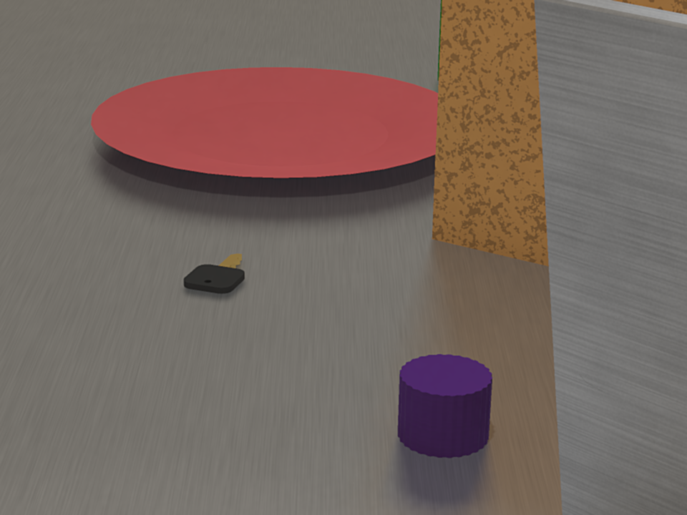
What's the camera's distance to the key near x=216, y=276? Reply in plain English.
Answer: I'd say 80 cm.
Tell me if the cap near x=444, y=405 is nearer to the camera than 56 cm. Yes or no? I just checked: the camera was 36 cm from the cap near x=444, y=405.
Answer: yes
